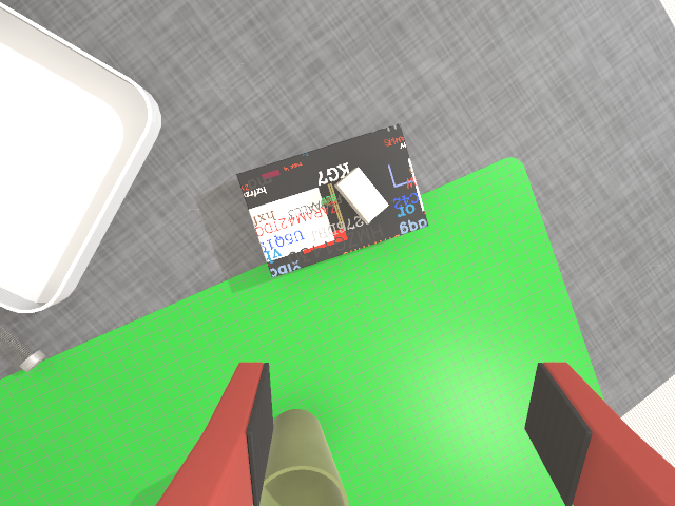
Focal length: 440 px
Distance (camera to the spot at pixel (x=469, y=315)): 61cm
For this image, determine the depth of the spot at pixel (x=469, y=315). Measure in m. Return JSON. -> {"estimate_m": 0.61}
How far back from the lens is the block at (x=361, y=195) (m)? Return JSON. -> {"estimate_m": 0.486}
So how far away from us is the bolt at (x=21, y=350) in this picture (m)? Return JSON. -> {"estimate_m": 0.528}
